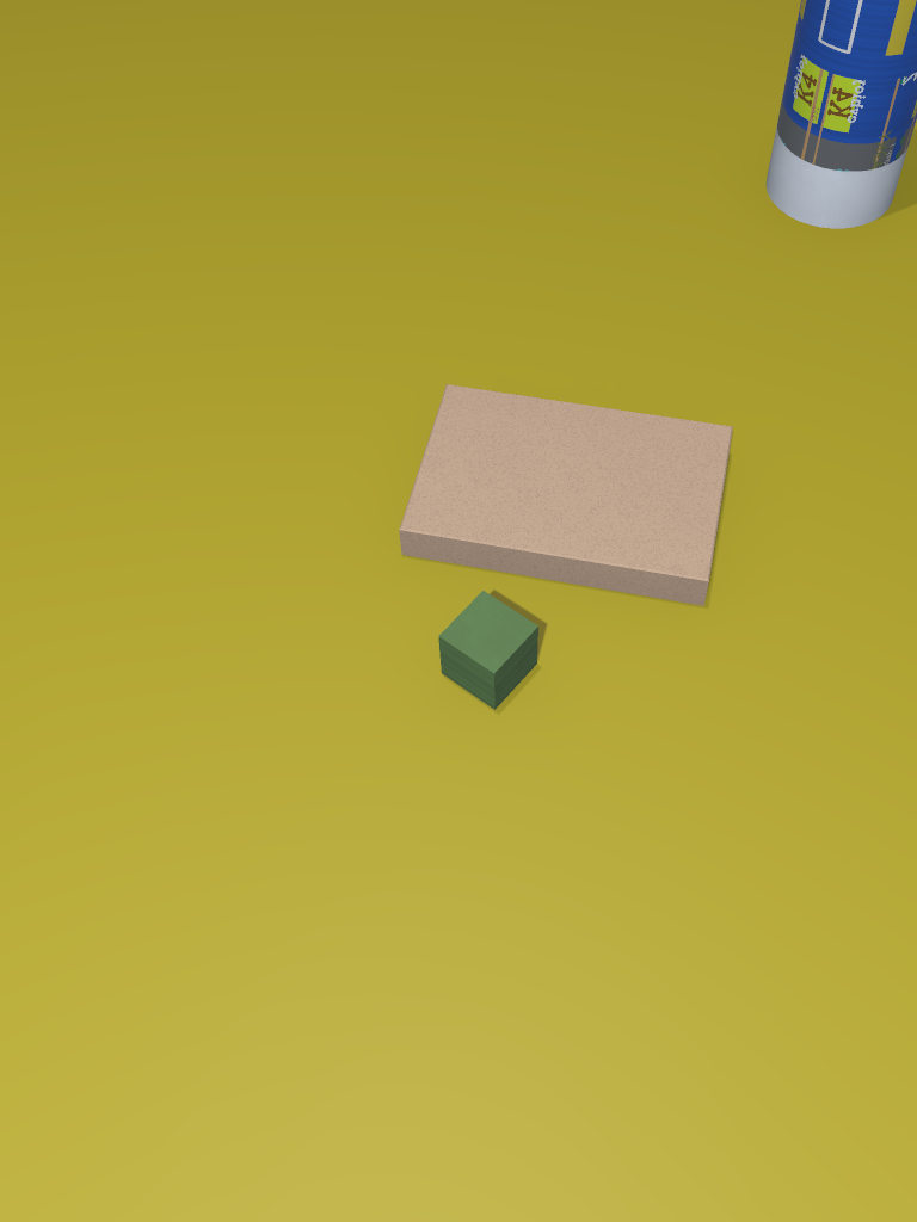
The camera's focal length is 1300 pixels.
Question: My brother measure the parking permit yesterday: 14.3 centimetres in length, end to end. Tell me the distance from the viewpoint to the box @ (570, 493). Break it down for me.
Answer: Real span: about 14.8 cm
Opposite edges: (420, 466), (718, 516)
Span in the image = sqrt((718 - 420)^2 + (516 - 466)^2) = 302 px
Distance = focal length * real span / span in the image = 1300 * 14.8 / 302 = 63.7 cm
